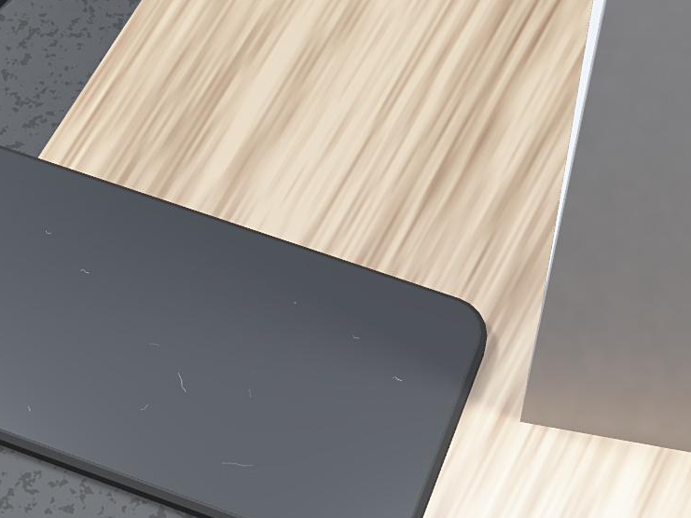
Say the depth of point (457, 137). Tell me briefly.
Close to 45.2 centimetres.

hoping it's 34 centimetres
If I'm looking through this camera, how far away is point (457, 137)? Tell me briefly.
Somewhere near 45.2 centimetres.

